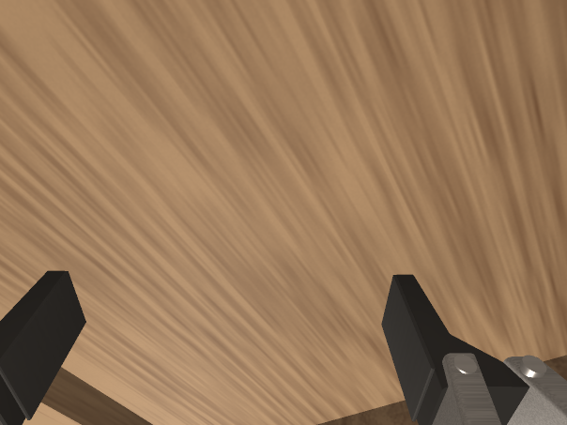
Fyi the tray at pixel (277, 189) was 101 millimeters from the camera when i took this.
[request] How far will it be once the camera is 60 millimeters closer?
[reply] 41 millimeters
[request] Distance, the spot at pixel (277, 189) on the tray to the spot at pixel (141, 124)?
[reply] 39 millimeters
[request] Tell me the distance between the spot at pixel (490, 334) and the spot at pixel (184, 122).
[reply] 130 millimeters
